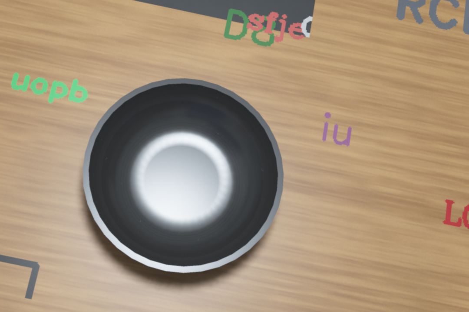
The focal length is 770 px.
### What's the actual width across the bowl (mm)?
103

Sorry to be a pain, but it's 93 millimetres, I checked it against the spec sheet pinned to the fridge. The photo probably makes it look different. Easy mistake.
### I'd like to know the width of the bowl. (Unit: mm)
93

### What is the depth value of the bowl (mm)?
378

